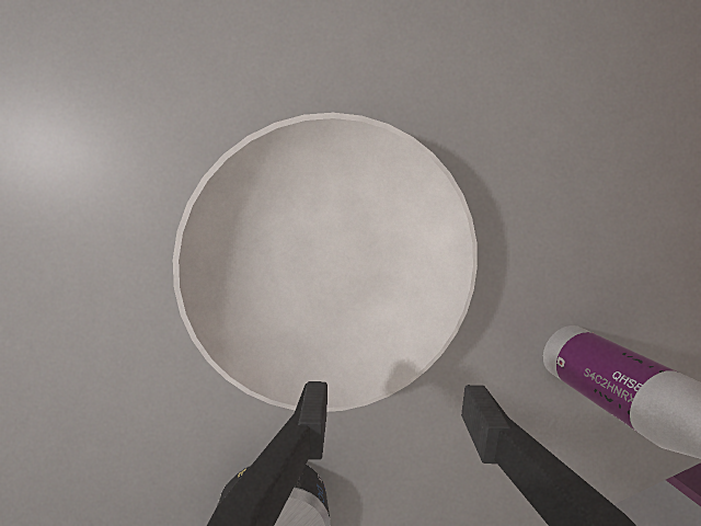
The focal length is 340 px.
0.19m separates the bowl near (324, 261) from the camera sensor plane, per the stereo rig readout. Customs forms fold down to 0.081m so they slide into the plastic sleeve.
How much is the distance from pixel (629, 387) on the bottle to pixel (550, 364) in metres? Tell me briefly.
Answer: Straight line: 0.053m.
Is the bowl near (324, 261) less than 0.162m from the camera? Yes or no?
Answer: No.
